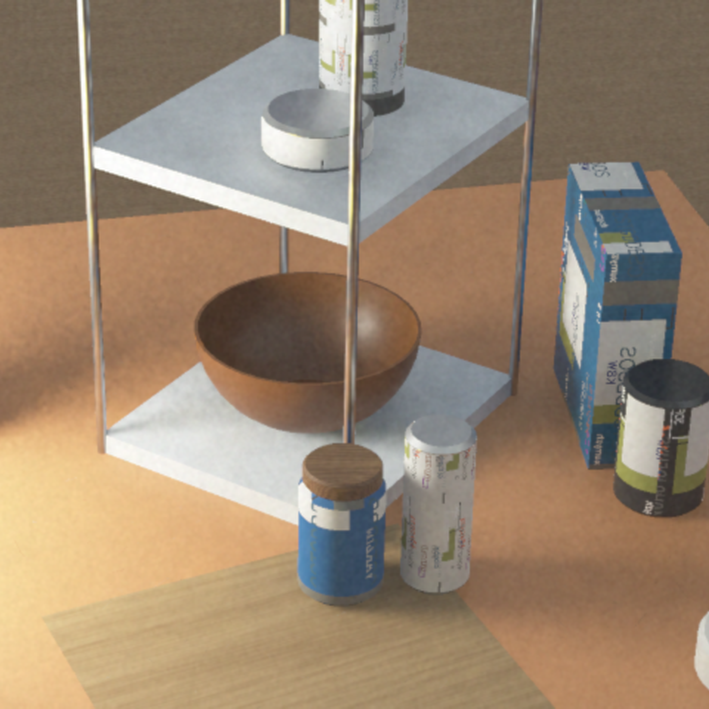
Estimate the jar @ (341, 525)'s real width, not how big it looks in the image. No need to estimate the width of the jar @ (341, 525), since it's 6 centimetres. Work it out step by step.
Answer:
Physical span = 6.0 cm (as stated)
Answer: 6.0 cm
